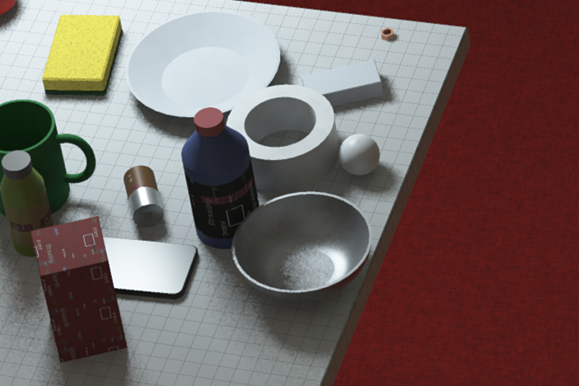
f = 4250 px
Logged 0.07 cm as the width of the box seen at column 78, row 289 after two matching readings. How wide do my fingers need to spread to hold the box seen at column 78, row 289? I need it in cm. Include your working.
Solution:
0.07 cm can't be right, so I'll go by the picture.
Depth ≈ 424.9 cm
Edge pixels: (45, 297), (112, 281)
Size in the image = sqrt((112 - 45)^2 + (297 - 281)^2) = 69 px
Real size = depth * size in the image / focal length = 424.9 * 69 / 4250 = 6.9 cm
